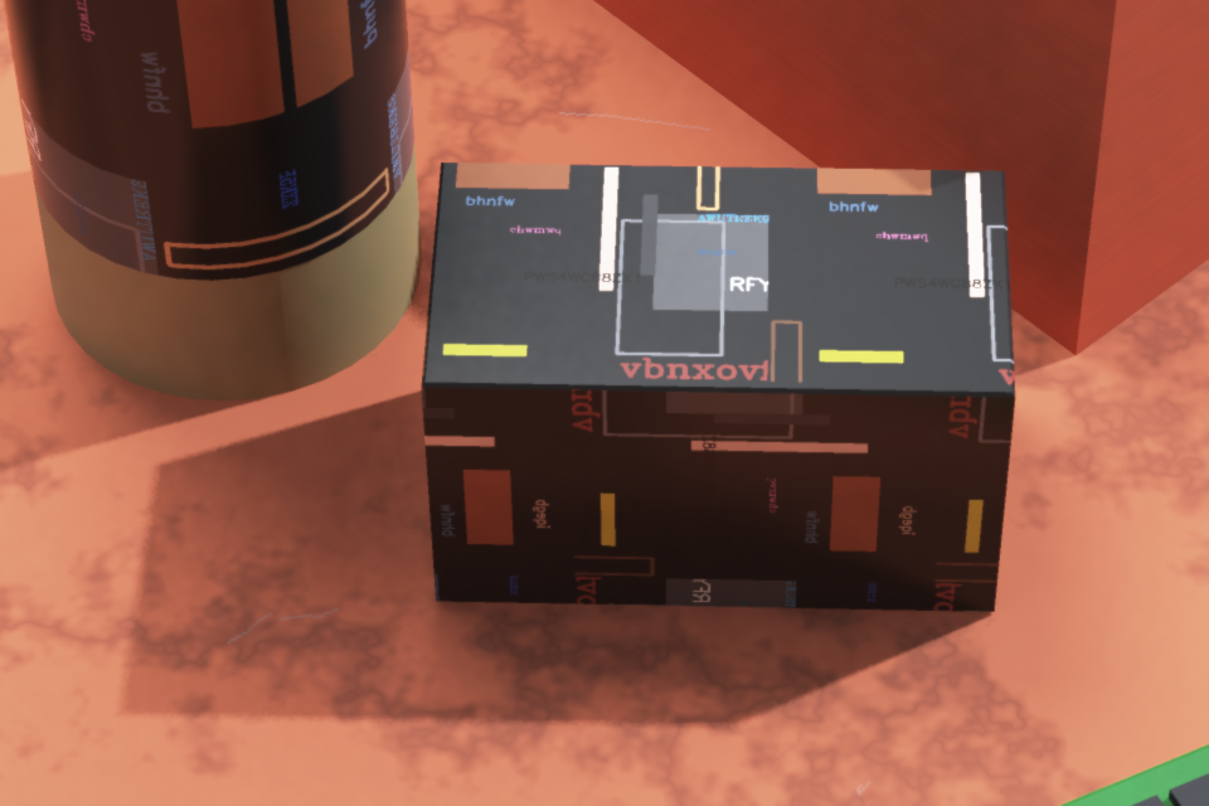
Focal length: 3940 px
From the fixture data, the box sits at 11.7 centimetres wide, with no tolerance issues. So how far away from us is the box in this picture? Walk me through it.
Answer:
Actual size = 11.7 cm (as stated)
Edge pixels: (422, 382), (1014, 391)
Apparent size = √((1014 - 422)² + (391 - 382)²) = 592 px
Depth = focal length × actual size / apparent size = 3940 × 11.7 / 592 = 77.9 cm
